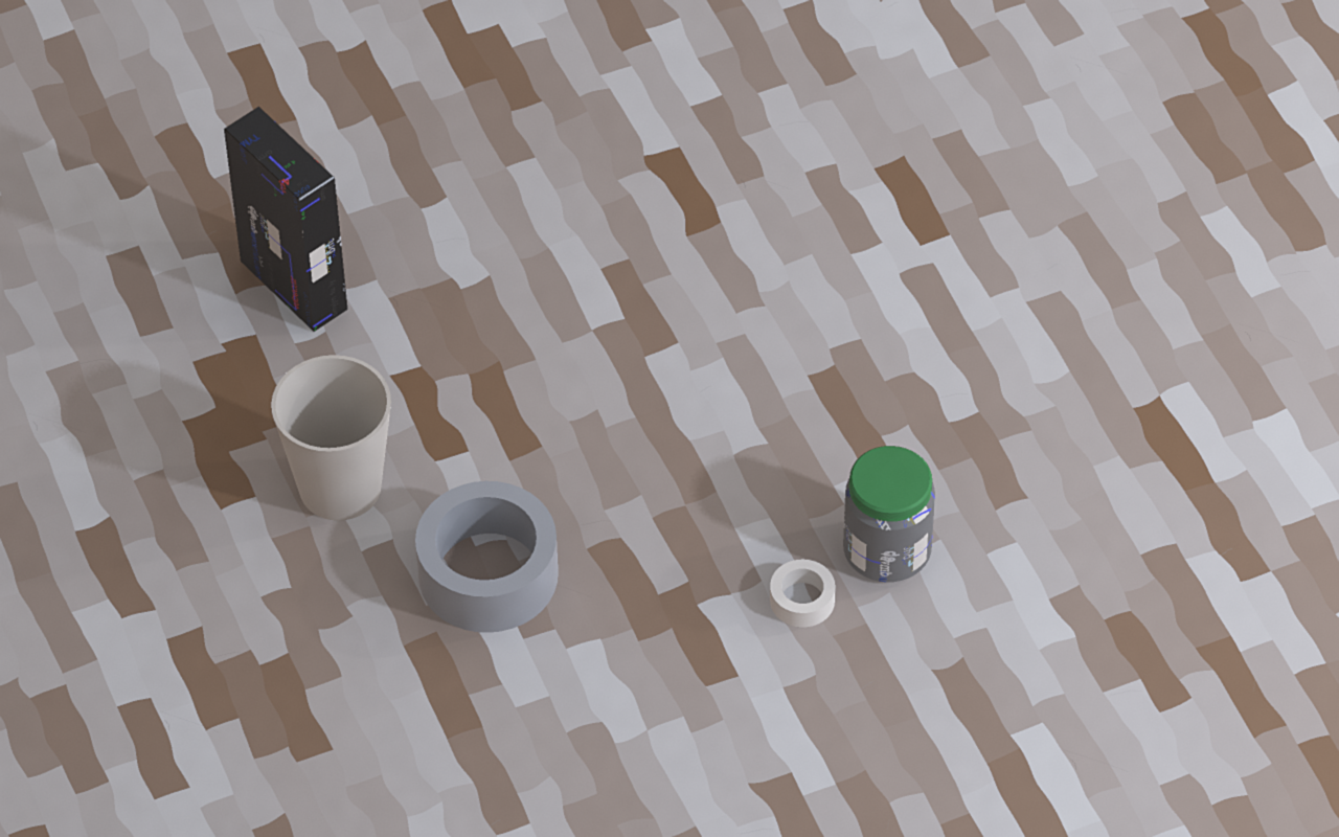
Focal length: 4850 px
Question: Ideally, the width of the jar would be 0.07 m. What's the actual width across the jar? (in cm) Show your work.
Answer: Distance ≈ 361.5 cm
Endpoints: (844, 511), (934, 516)
Size in the image = √((934 − 844)² + (516 − 511)²) = 90 px
True size = distance × size in the image ÷ focal length = 361.5 × 90 ÷ 4850 = 6.7 cm
